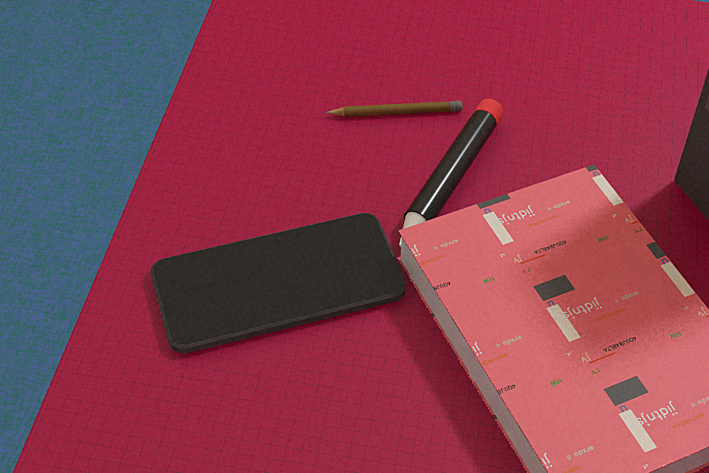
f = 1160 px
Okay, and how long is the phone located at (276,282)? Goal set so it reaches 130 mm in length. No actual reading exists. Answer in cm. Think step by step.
Depth ≈ 72.7 cm
Endpoints: (159, 309), (392, 252)
Size in pixels = √((392 − 159)² + (309 − 252)²) = 240 px
Real size = depth × size in pixels / focal length = 72.7 × 240 / 1160 = 15.0 cm
